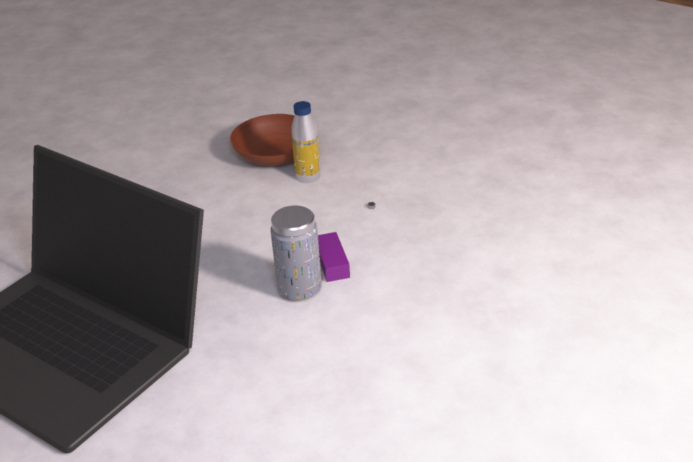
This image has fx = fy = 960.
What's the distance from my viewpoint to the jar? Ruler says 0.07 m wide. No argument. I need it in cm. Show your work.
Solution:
Real size ≈ 7.0 cm (as stated)
Endpoints: (274, 254), (318, 251)
Apparent size = sqrt((318 - 274)^2 + (254 - 251)^2) = 44 px
Distance from the camera = focal length * real size / apparent size = 960 * 7.0 / 44 = 152.7 cm
